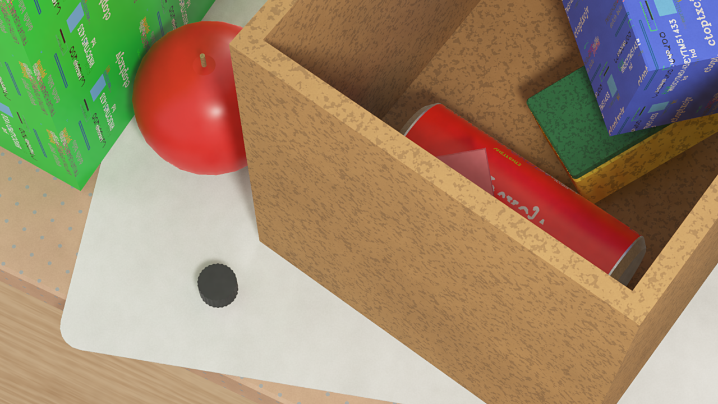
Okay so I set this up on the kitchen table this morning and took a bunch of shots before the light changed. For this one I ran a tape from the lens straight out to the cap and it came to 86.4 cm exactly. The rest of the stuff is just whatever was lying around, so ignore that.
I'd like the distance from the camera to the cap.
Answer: The depth is 86.4 cm.
